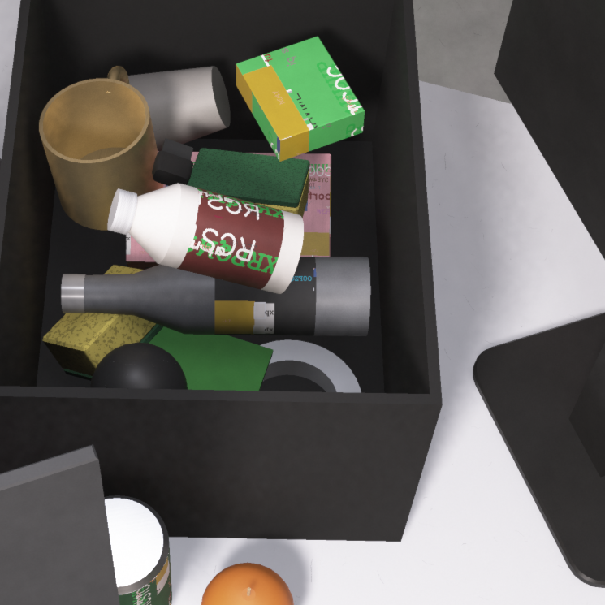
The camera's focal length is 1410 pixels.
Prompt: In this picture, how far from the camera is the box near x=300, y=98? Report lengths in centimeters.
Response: 108.6 centimeters

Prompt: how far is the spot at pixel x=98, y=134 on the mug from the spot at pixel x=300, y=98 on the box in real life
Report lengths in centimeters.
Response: 16.6 centimeters

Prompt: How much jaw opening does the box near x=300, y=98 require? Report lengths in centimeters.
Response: 7.6 centimeters

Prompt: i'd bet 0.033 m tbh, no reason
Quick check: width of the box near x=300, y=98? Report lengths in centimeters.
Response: 7.6 centimeters

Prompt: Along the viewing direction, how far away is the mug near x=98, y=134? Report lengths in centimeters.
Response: 113.1 centimeters

